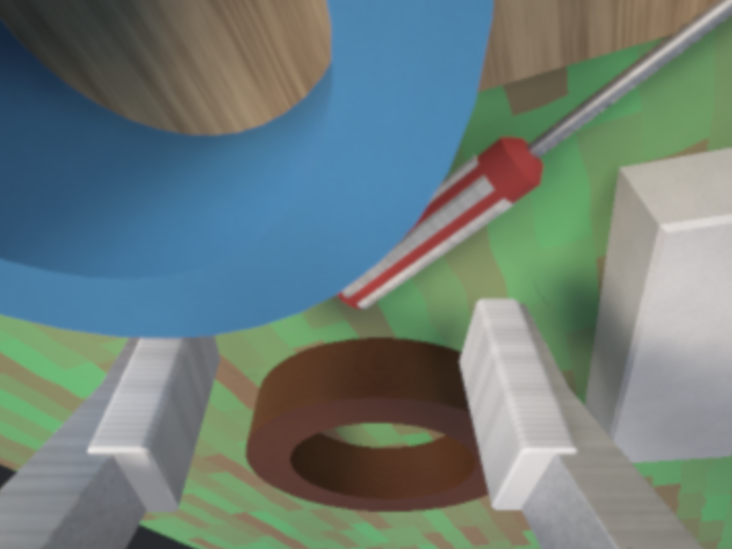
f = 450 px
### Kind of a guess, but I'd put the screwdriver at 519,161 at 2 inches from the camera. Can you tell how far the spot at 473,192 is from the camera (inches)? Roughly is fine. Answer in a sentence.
The camera is 4 inches from the spot at 473,192.

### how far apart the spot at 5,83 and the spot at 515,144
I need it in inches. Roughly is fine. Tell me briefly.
approx 4 inches

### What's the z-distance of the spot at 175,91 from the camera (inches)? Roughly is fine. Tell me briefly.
Maybe 4 inches.

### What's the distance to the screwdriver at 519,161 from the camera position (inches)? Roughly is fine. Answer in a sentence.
Its depth is about 4 inches.

